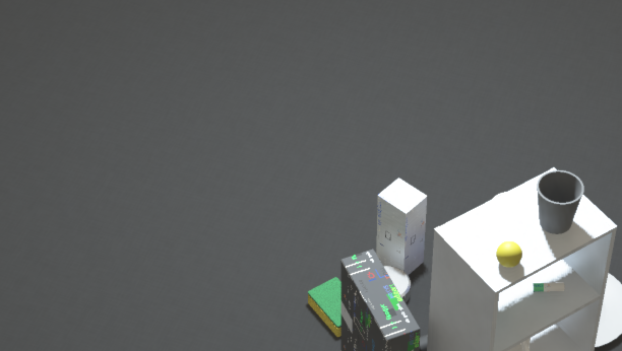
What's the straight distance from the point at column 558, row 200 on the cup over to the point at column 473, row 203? My estimate is 2.3 ft.
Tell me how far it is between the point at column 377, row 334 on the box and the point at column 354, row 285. 0.3 ft
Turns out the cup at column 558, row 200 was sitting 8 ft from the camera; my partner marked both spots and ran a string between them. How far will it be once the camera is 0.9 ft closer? That comes to 7.1 ft.
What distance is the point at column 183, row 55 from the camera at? The depth is 11.3 ft.
